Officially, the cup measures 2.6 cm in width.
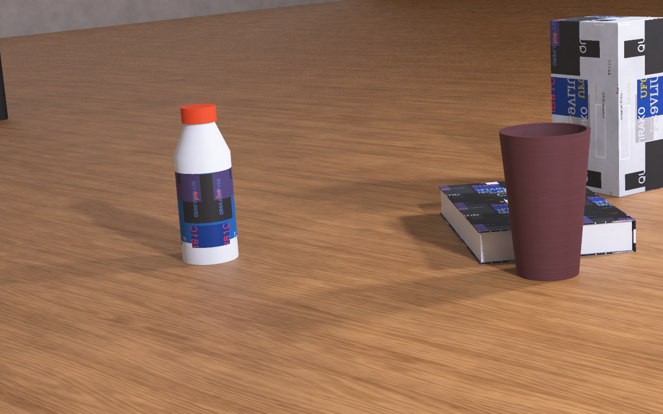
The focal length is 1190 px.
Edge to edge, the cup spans 2.6 cm.
